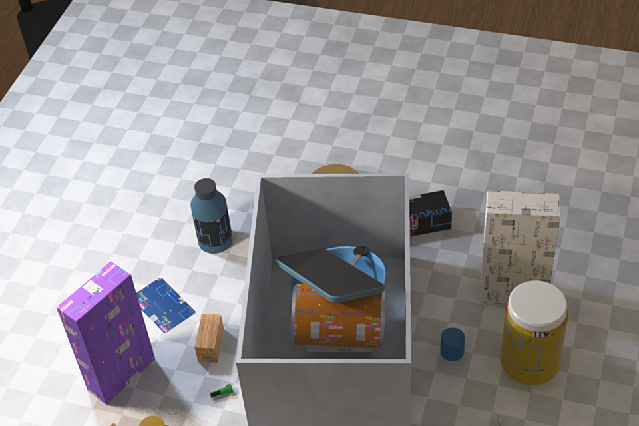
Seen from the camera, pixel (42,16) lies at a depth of 2.71 metres.
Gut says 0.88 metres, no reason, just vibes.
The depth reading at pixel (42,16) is 2.71 metres.
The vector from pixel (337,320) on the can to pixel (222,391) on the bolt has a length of 0.22 metres.
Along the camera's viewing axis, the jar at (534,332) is 1.36 metres out.
